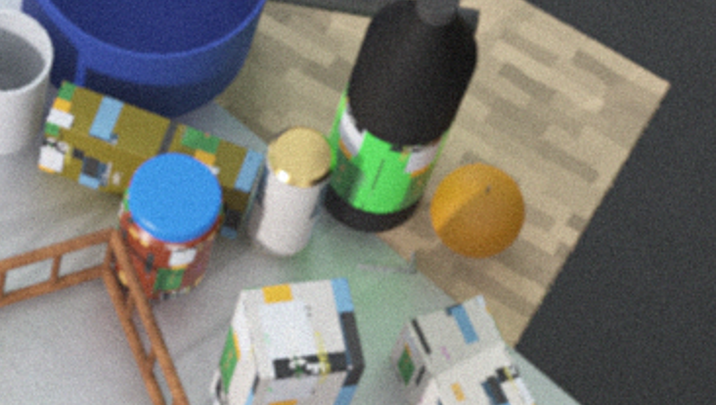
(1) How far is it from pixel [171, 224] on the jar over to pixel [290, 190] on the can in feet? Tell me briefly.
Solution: Looks like 0.3 feet.
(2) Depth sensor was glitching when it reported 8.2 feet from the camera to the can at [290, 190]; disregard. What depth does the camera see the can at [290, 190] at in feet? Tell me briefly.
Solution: About 8 feet from the camera.
